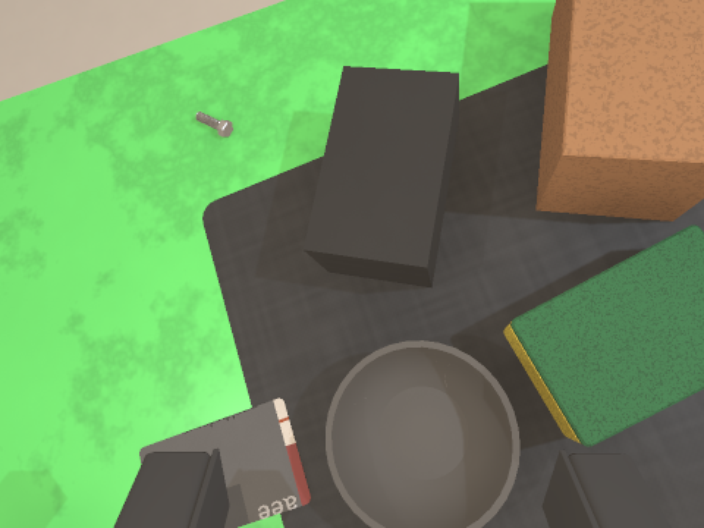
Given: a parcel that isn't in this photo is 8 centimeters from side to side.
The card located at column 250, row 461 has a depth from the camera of 26 centimeters.
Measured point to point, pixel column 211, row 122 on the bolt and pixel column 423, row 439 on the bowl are 22 centimeters apart.
